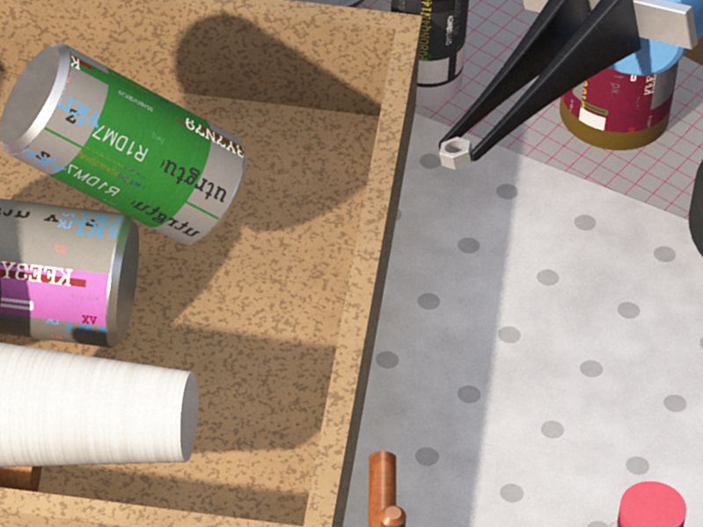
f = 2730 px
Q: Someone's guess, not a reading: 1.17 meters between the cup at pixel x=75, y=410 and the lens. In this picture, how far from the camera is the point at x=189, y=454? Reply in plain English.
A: In camera coordinates, the point at x=189, y=454 has a depth of 1.39 meters.
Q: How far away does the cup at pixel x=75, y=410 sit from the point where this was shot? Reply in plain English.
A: Relative to the camera, the cup at pixel x=75, y=410 sits at a depth of 1.37 meters.
